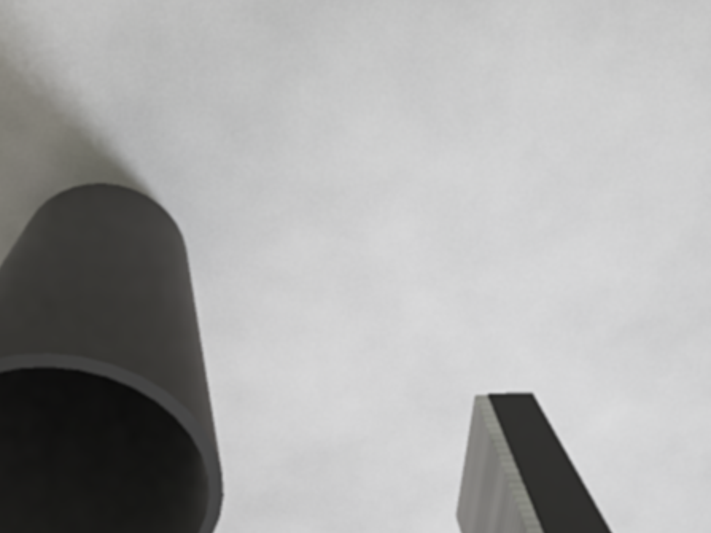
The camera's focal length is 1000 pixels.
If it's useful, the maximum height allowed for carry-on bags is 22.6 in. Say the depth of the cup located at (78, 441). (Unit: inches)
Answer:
10
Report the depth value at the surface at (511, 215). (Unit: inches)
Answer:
11.5
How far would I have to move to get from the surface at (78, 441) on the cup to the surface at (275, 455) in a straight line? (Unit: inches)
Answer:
3.5
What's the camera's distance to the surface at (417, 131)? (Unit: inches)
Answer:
10.9
